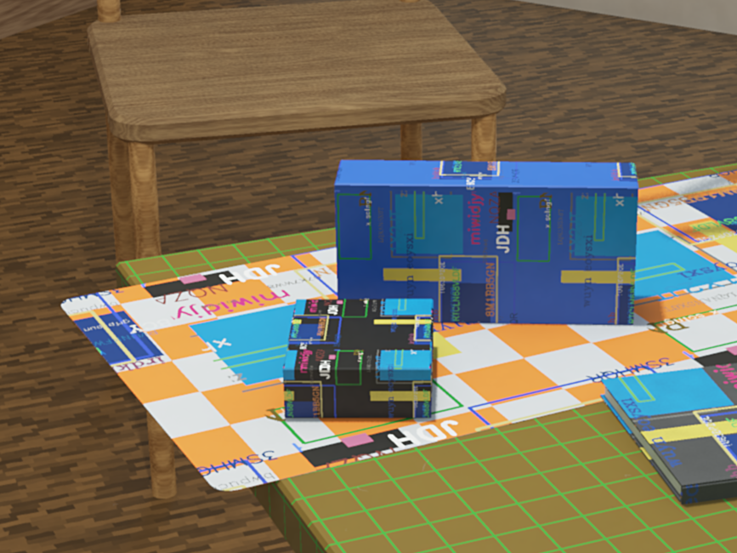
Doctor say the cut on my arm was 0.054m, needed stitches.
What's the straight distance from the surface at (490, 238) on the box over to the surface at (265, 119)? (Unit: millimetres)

1058

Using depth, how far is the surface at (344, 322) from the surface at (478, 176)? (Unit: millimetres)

119

